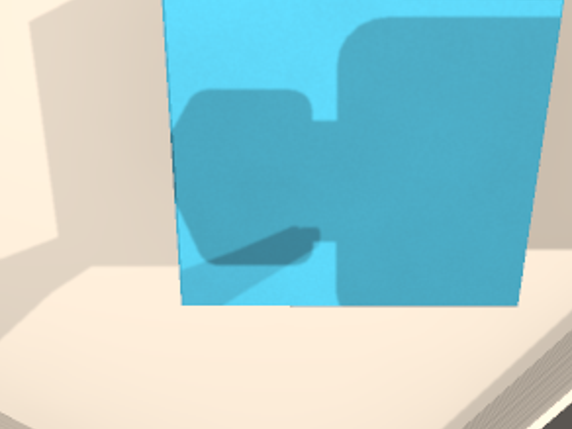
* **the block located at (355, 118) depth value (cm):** 13.9
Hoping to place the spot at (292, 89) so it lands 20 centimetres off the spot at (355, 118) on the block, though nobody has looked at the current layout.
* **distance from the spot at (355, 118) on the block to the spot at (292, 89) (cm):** 1.2
